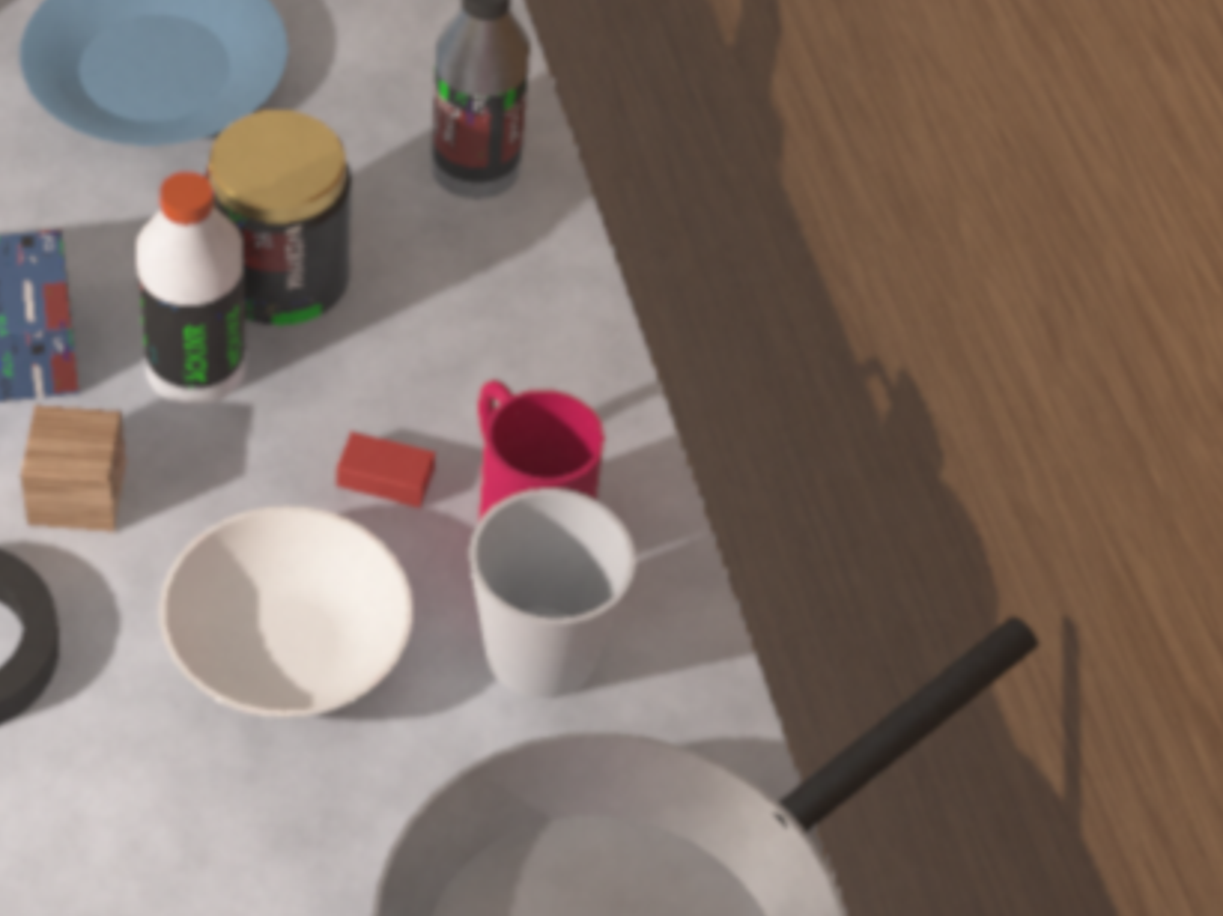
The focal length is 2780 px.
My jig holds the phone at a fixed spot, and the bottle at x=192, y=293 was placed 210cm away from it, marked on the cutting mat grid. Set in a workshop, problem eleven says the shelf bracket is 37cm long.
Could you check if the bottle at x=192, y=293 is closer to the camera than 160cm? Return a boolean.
False

